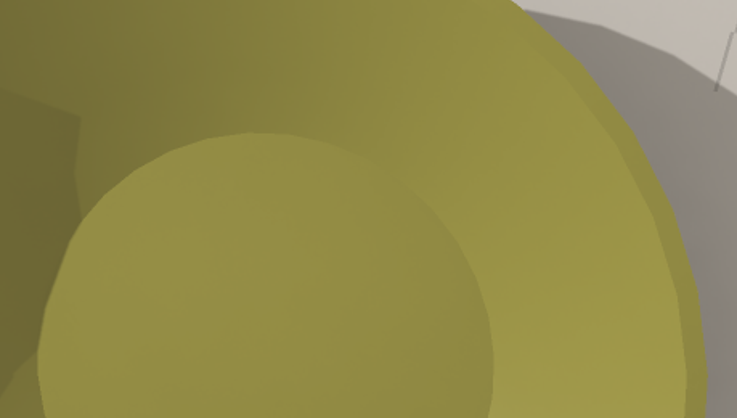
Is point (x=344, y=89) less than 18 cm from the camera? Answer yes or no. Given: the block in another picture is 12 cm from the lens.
Yes.
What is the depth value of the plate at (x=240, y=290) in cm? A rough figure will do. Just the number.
16
